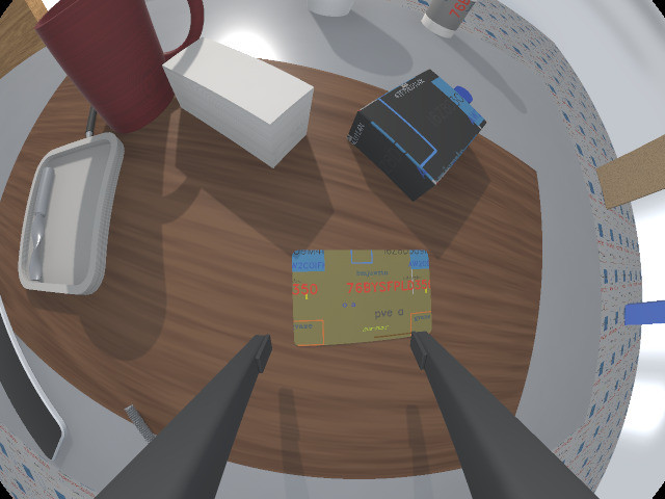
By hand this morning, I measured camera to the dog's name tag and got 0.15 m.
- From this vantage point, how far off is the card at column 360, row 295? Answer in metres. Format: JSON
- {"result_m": 0.14}
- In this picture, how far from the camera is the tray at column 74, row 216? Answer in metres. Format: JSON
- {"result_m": 0.11}
